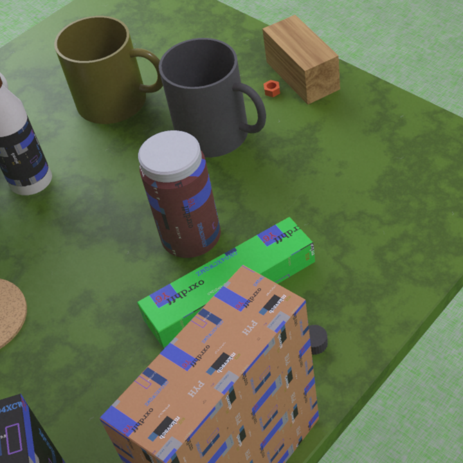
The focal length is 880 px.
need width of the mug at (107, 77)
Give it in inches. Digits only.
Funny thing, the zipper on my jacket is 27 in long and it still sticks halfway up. 4.2
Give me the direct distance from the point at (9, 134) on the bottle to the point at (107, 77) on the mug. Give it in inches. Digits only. 5.7
